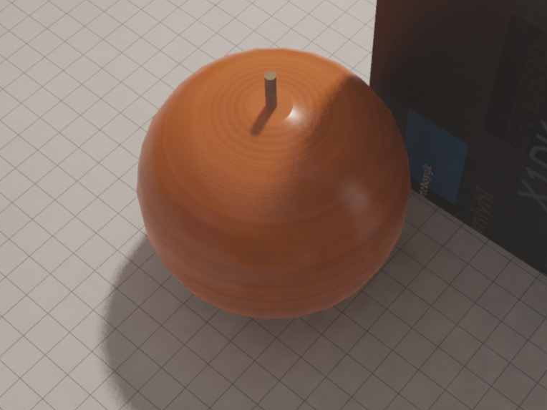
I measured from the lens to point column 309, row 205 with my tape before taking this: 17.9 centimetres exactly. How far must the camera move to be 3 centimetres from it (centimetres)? 14.9 centimetres
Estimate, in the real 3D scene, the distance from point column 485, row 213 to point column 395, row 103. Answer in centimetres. 3.1 centimetres
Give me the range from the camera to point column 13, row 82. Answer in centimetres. 25.1 centimetres
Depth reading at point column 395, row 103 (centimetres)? 21.2 centimetres
